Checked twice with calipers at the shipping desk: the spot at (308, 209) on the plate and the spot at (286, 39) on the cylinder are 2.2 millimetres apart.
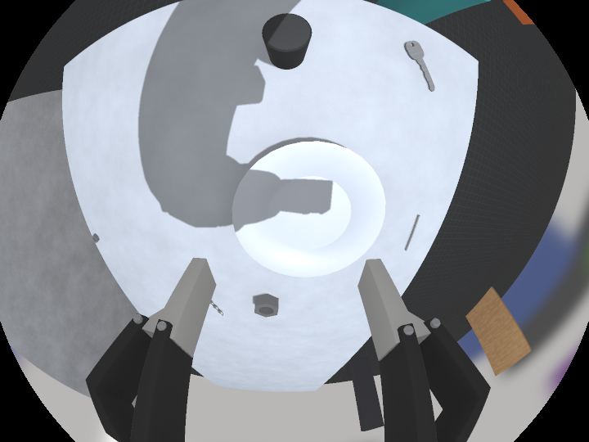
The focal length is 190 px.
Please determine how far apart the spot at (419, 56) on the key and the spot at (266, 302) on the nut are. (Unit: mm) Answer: 323 millimetres
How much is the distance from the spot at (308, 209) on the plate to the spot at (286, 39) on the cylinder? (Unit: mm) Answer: About 139 millimetres, going by the photo. Is 2.2 millimetres a typo?
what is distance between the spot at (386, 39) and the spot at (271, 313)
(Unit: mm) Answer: 339 millimetres
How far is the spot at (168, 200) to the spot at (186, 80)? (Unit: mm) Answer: 120 millimetres
